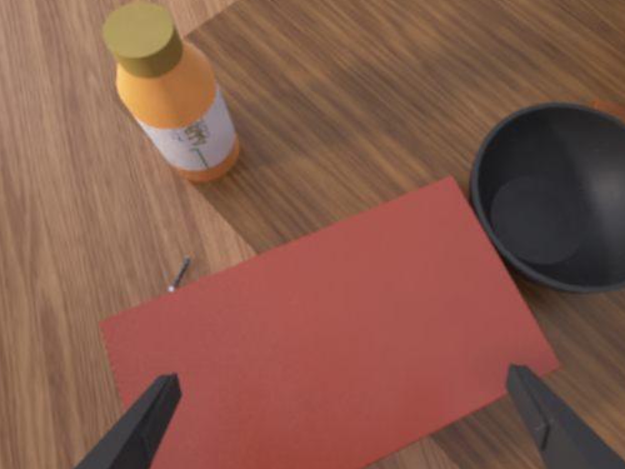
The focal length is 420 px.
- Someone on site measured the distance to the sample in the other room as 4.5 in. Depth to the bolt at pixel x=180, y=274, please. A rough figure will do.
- 10 in
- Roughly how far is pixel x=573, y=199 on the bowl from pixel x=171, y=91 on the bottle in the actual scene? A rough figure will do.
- 10 in
